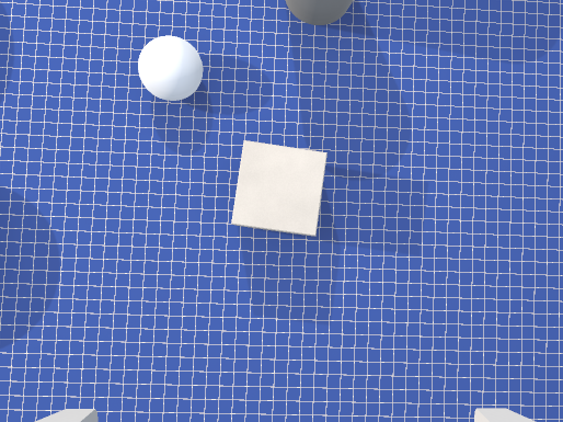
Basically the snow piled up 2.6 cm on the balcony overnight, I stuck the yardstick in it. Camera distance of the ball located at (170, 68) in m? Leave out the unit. 0.319
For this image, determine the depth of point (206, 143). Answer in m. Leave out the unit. 0.359
